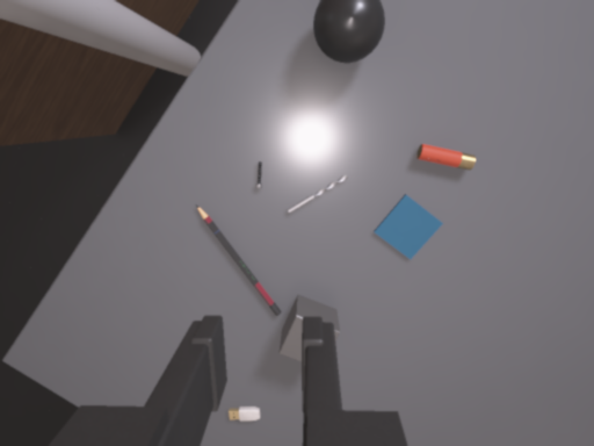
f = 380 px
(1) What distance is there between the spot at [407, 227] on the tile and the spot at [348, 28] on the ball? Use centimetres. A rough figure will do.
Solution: 19cm
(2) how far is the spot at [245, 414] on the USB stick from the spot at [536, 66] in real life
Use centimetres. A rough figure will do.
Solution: 46cm
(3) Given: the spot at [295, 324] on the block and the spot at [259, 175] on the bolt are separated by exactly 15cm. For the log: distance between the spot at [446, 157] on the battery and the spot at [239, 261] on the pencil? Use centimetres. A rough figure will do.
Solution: 23cm
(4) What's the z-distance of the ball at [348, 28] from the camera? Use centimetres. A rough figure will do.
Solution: 29cm
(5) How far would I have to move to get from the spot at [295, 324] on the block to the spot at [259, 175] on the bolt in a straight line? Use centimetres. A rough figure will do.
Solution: 15cm
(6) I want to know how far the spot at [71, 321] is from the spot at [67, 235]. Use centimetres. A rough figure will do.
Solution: 112cm
